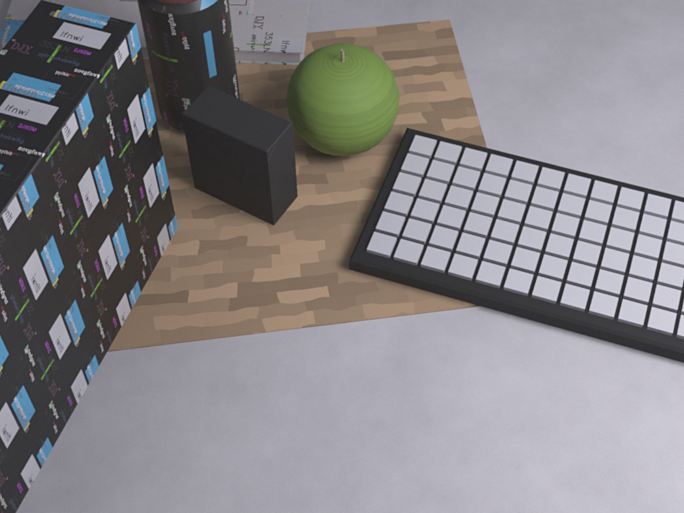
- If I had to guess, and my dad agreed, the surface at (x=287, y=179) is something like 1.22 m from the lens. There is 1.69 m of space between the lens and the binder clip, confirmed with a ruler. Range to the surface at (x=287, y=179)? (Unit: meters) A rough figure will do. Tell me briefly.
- Roughly 0.77 m.
